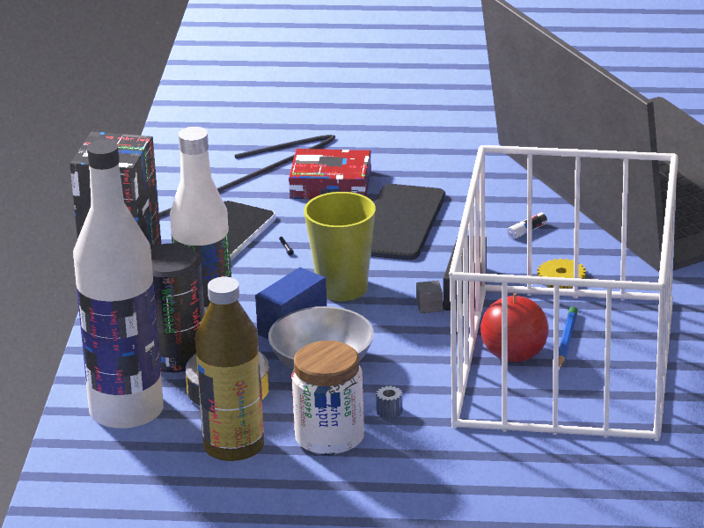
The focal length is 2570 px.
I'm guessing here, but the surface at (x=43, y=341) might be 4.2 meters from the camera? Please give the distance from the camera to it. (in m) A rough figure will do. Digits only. 3.9
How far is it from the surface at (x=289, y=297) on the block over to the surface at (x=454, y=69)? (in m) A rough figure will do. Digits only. 0.7
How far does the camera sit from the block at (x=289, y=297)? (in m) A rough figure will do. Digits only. 2.7
